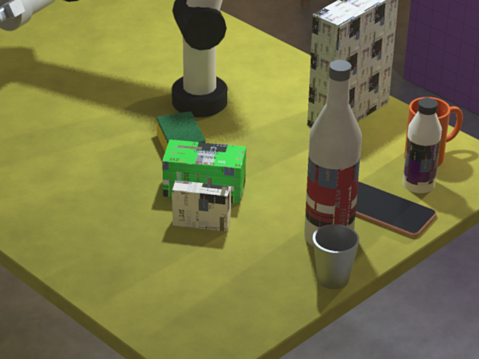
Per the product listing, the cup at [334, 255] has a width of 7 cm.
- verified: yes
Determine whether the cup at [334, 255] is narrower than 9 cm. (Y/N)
Y
